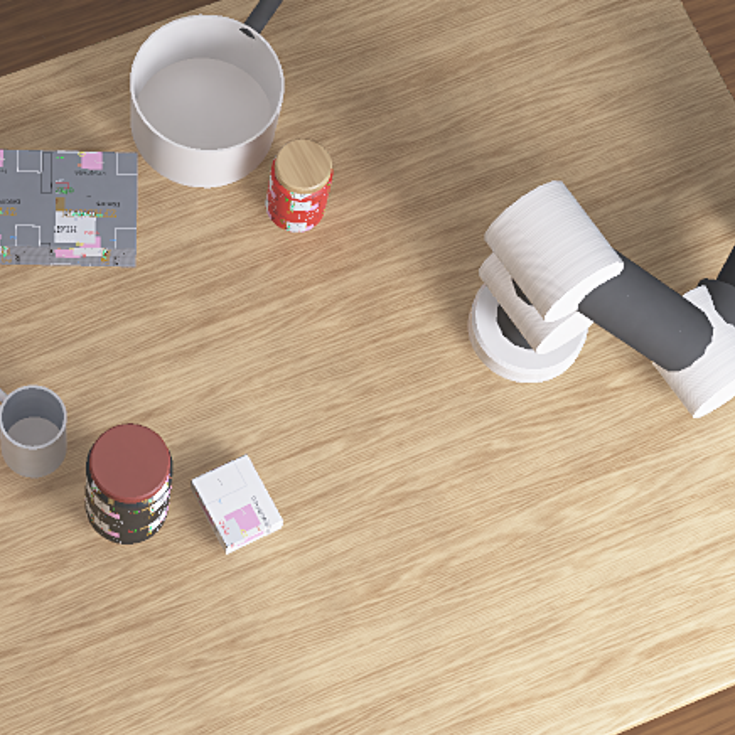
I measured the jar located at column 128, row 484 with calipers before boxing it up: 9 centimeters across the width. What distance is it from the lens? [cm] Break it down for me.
Real size ≈ 9.0 cm (given)
Edges: (86, 483), (171, 483)
Apparent size = 171 − 86 = 85 px
Focal length ≈ 2470 px
Distance from the camera = focal length × real size ÷ apparent size = 2470 × 9.0 ÷ 85 = 261.5 cm
